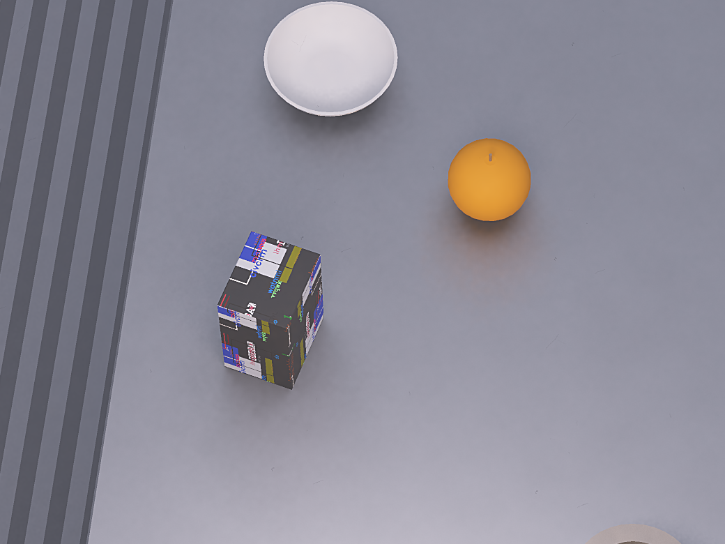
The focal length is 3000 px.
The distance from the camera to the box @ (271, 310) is 8.3 ft.
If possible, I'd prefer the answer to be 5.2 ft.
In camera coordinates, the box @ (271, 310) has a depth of 8.3 ft.
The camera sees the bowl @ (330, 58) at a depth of 9.1 ft.
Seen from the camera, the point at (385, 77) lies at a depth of 9 ft.
